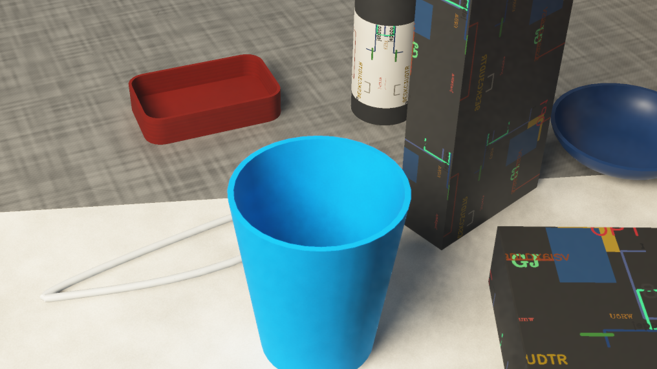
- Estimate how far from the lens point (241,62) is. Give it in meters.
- 0.738 meters
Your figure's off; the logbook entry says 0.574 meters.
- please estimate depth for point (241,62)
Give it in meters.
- 0.574 meters
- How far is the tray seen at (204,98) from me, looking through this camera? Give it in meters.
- 0.561 meters
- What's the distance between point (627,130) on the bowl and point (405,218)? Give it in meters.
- 0.228 meters
